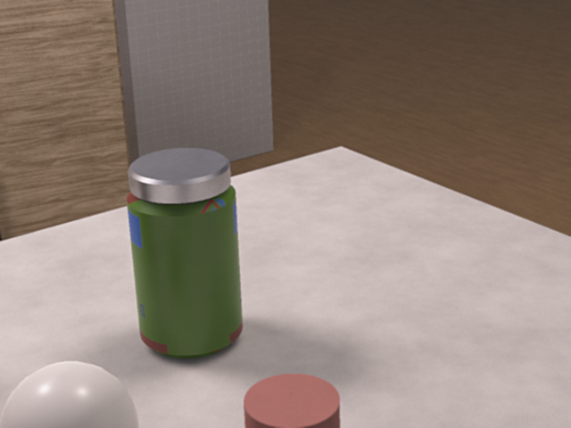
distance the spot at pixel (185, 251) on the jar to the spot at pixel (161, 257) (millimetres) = 14
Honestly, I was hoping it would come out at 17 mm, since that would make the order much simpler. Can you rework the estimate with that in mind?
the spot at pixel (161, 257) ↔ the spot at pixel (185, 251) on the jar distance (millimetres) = 14
